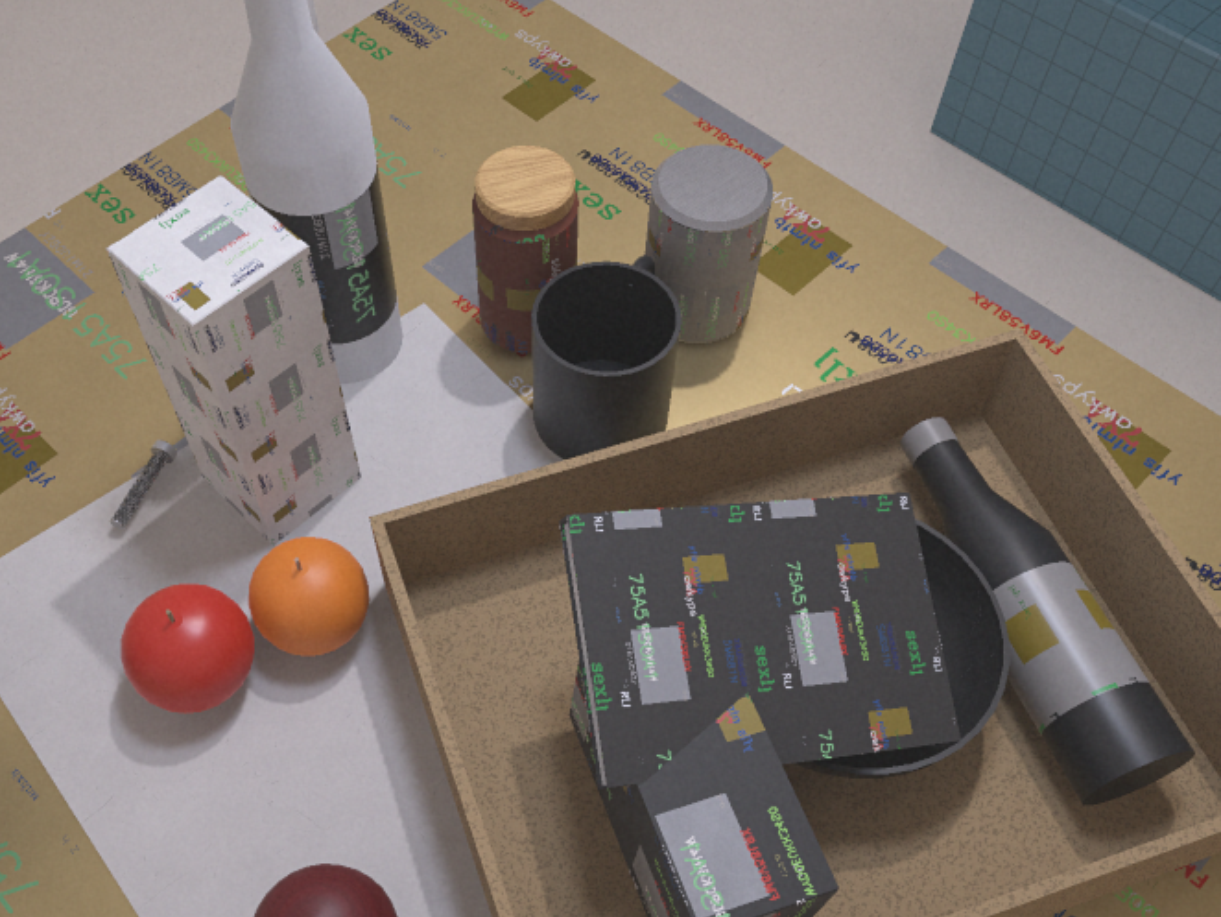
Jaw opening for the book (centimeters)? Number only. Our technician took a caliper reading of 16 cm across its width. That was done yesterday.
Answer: 16
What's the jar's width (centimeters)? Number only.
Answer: 7.8
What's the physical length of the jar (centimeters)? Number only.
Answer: 17
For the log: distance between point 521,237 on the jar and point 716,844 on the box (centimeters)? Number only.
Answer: 48.5
